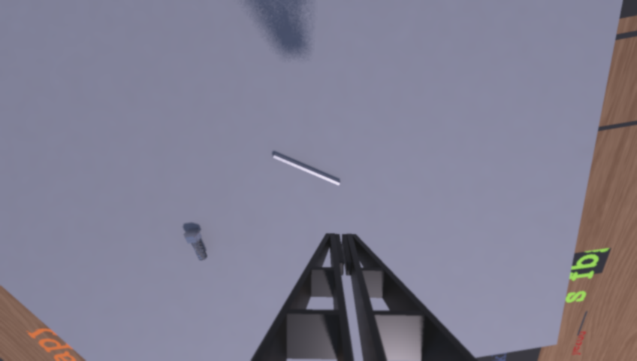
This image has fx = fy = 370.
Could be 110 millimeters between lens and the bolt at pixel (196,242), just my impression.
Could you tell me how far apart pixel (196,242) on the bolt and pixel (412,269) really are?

~149 millimeters.

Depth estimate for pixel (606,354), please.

~335 millimeters.

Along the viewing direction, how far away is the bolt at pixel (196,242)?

~234 millimeters.

